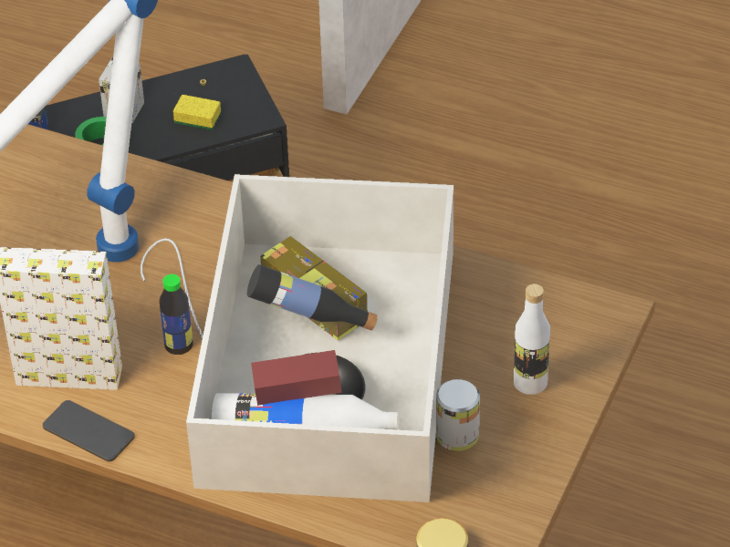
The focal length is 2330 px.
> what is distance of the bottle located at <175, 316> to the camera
4.1 m
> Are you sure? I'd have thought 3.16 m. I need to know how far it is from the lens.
4.1 m
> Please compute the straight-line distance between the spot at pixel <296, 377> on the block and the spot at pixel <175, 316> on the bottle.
0.3 m
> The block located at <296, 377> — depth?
3.91 m
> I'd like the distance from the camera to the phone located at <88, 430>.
4.04 m
